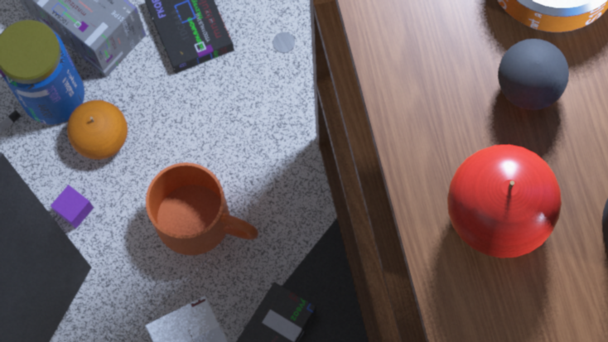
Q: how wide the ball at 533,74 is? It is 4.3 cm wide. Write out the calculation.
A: Actual span = 4.3 cm (your figure)
No estimate is needed, so the answer is 4.3 cm.
